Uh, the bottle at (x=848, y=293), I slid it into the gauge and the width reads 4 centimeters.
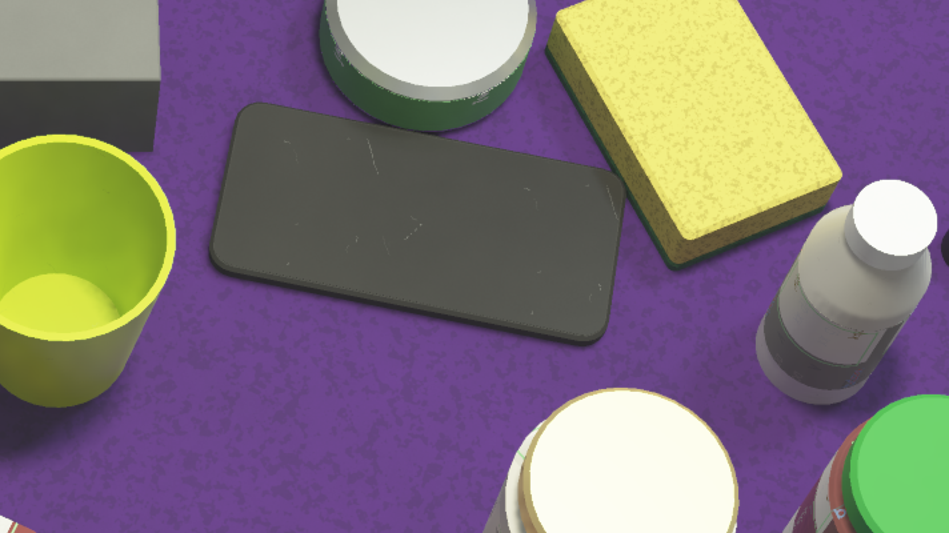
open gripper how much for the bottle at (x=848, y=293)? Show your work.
Physical span ≈ 4.0 cm (your figure)
No estimate is needed, so the answer is 4.0 cm.
